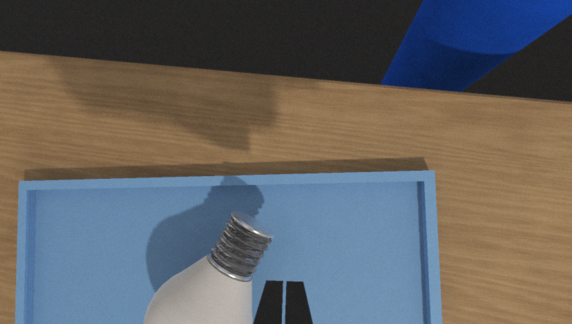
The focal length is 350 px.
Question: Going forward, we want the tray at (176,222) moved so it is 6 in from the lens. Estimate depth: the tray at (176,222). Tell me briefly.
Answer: 8.4 in.

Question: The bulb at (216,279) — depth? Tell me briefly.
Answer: About 6.5 in from the camera.

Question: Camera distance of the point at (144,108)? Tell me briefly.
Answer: Close to 8.8 in.

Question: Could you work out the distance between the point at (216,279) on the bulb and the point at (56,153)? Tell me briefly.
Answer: roughly 5.8 in

